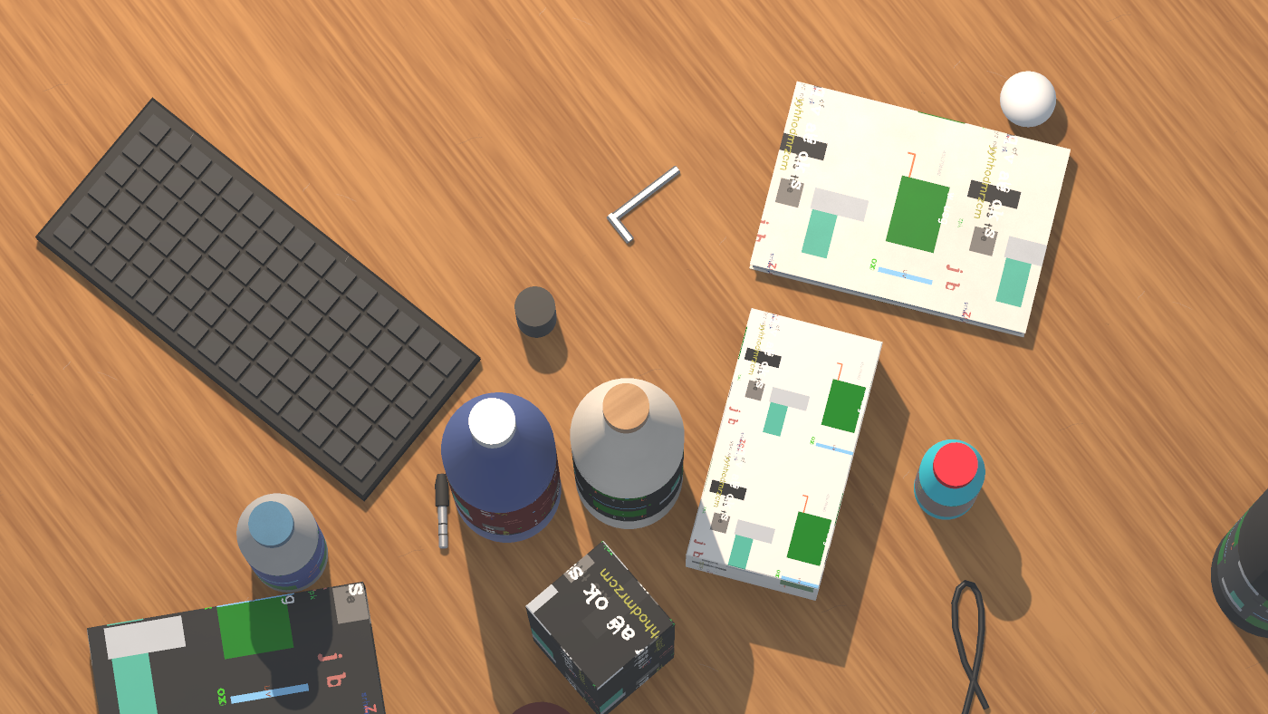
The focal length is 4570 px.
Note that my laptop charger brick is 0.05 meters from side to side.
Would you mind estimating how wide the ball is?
0.04 meters.
